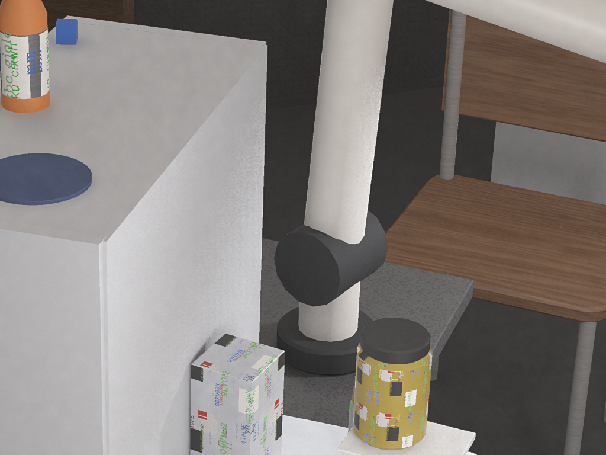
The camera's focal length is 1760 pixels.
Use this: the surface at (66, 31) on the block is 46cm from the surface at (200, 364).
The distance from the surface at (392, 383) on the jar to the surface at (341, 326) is 56cm.
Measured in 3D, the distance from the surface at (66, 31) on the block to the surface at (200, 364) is 46cm.
